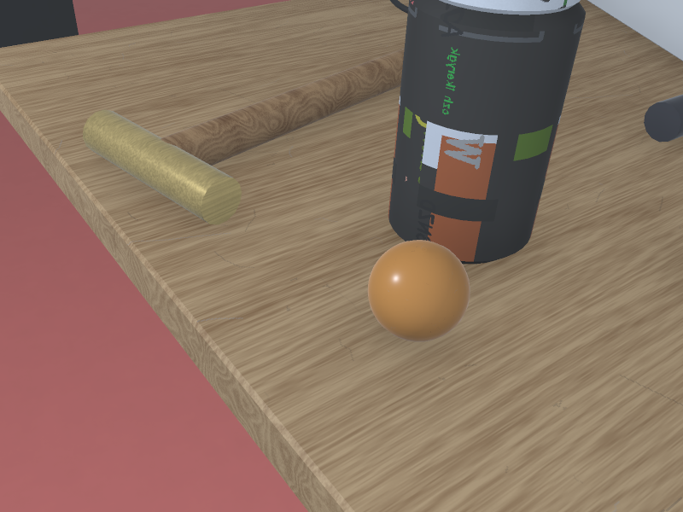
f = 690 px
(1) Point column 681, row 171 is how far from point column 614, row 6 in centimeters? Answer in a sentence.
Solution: The Euclidean distance from point column 614, row 6 to point column 681, row 171 measures 31.8 centimetres.
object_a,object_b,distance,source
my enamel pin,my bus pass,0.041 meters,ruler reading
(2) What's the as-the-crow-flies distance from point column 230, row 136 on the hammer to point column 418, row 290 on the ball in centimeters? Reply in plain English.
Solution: Straight-line distance, point column 230, row 136 on the hammer to point column 418, row 290 on the ball: 18.4 centimetres.
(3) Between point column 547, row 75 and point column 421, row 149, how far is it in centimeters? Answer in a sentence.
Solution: The distance from point column 421, row 149 to point column 547, row 75 is 6.3 centimetres.
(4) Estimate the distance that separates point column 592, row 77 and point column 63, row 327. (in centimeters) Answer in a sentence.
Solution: In the real scene, point column 592, row 77 and point column 63, row 327 are separated by 138.4 centimetres, point to point.
